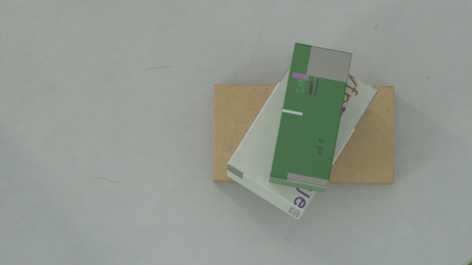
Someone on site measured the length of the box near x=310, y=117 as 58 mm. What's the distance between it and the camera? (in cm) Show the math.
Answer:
Real size ≈ 5.8 cm (your figure)
Edge pixels: (297, 188), (323, 48)
Size in the image = √((323 - 297)² + (188 - 48)²) = 142 px
Focal length ≈ 1810 px
Distance from the camera = focal length · real size / size in the image = 1810 · 5.8 / 142 = 73.9 cm
